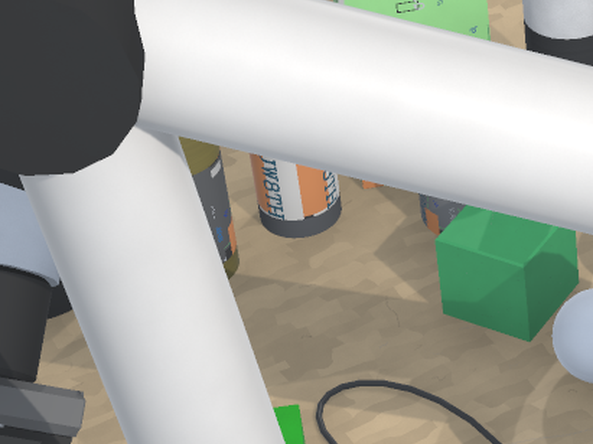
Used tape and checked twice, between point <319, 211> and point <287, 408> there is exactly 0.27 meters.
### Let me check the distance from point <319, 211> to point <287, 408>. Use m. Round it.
0.27 meters

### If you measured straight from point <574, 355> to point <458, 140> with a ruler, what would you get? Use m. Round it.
0.65 meters

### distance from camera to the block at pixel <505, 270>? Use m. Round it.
1.82 meters

